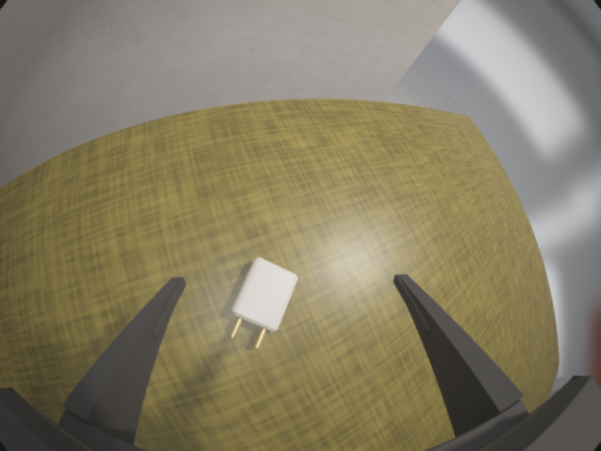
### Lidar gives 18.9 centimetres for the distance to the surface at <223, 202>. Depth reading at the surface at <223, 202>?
18.9 centimetres

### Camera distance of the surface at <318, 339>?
17 centimetres

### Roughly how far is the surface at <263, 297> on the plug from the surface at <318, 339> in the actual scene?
6 centimetres

